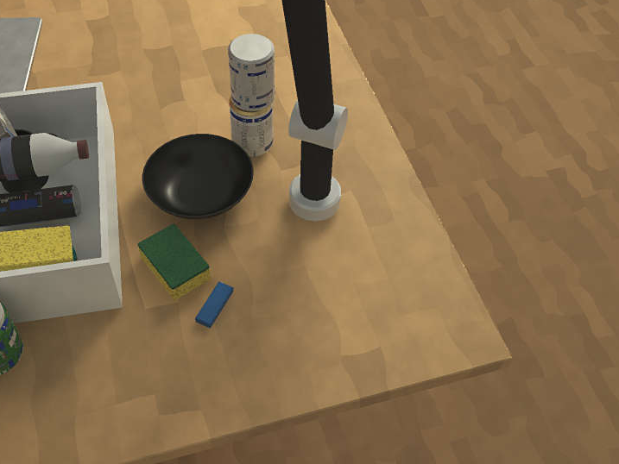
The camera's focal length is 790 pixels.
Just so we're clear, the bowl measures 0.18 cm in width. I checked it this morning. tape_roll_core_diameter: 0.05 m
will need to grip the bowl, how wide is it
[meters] I think there's been a mix-up: it looks like 0.18 m, not 0.18 cm.
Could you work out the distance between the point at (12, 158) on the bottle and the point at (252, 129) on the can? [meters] 0.39 m
